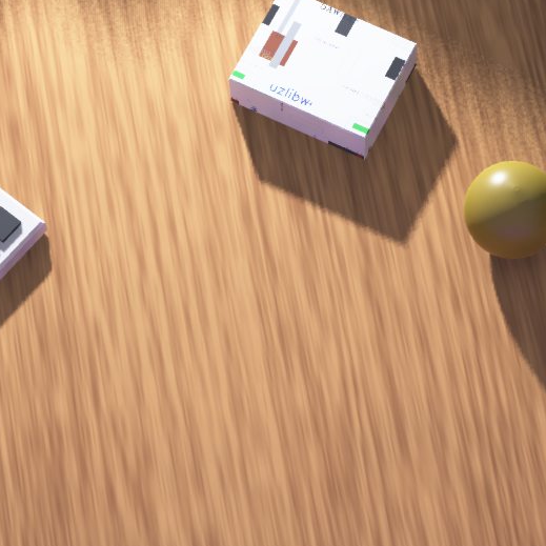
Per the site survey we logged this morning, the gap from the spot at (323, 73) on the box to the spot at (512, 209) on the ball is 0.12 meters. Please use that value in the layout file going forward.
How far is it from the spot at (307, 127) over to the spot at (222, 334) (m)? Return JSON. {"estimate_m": 0.11}
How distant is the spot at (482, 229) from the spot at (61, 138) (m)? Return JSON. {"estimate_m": 0.21}
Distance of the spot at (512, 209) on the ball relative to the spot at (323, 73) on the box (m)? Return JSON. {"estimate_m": 0.12}
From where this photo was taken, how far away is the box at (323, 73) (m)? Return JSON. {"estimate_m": 1.01}
